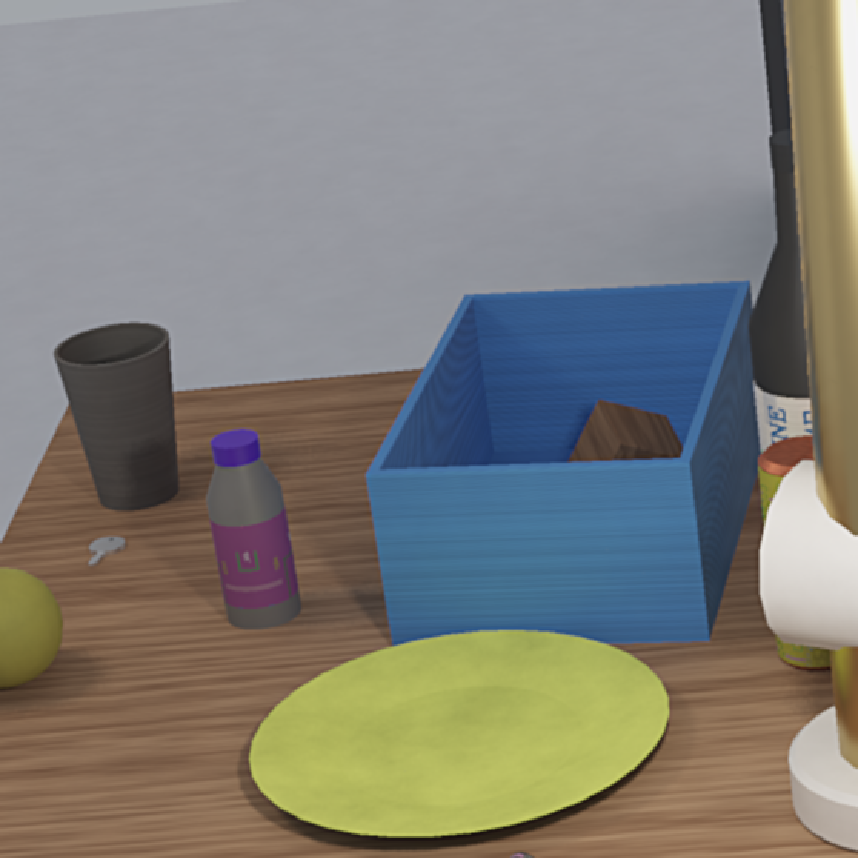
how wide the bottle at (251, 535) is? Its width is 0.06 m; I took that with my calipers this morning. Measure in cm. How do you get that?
Actual size = 6.0 cm (given)
So the width is 6.0 cm.
